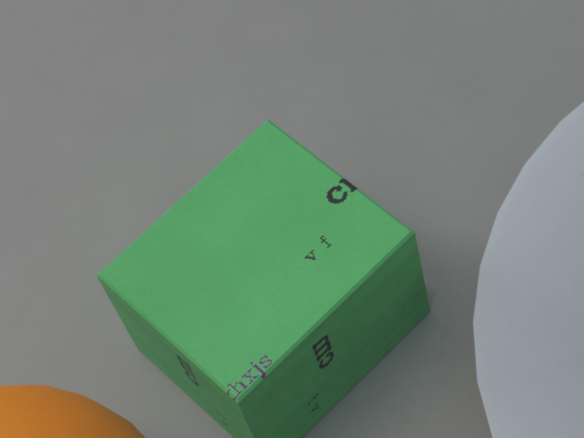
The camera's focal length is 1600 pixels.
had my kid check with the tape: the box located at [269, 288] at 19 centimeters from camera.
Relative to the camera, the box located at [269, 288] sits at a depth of 19 centimeters.
